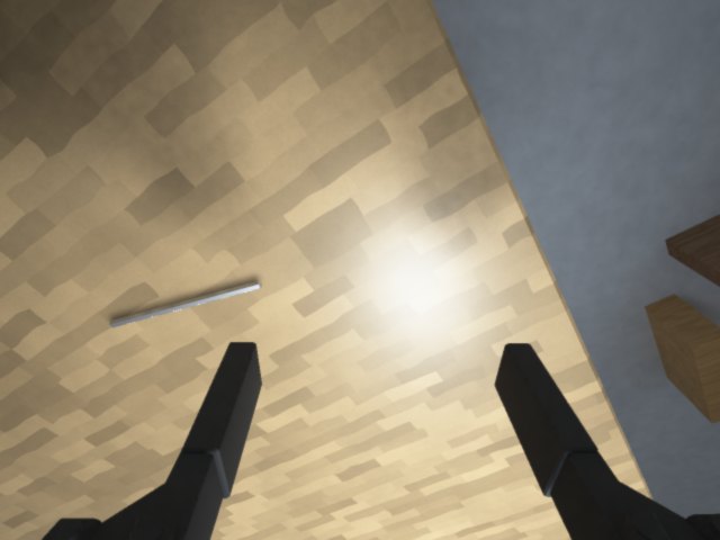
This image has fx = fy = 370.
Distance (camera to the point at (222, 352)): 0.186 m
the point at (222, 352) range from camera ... 0.186 m
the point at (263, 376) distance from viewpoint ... 0.194 m
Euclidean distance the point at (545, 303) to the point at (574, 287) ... 1.271 m
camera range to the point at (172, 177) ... 0.142 m
